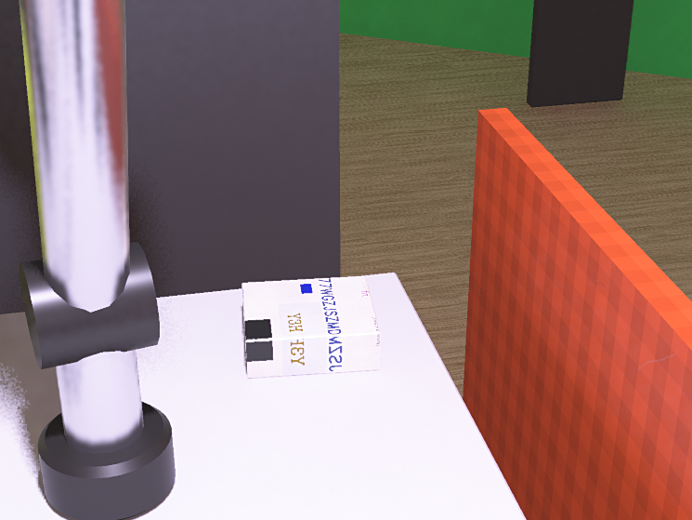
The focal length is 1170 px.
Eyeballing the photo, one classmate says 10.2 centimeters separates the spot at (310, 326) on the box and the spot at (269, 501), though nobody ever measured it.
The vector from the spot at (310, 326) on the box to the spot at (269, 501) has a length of 13.3 centimeters.
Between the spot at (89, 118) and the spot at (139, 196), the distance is 55.7 centimeters.
